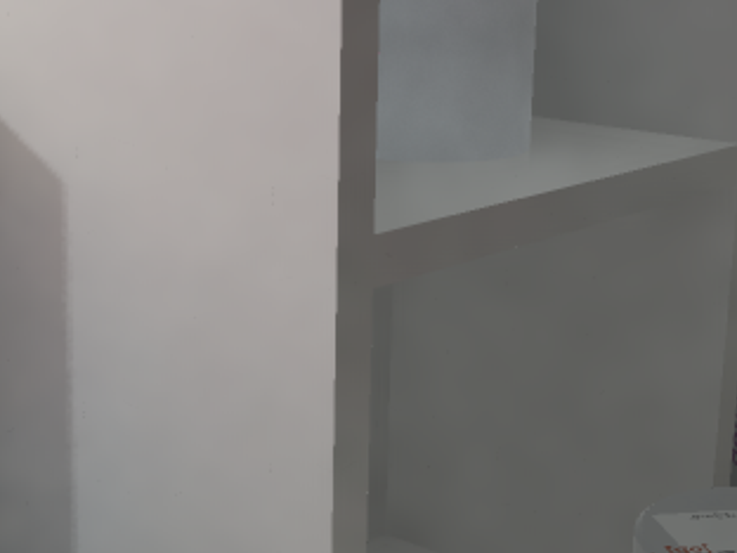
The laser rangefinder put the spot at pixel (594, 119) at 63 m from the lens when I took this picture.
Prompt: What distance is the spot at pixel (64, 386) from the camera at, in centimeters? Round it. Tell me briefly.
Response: I'd estimate 49 cm.

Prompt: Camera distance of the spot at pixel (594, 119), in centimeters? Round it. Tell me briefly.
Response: 63 m can't be right. It looks like about 63 cm.

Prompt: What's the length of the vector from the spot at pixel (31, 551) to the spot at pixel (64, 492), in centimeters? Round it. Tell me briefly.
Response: Roughly 3 cm.

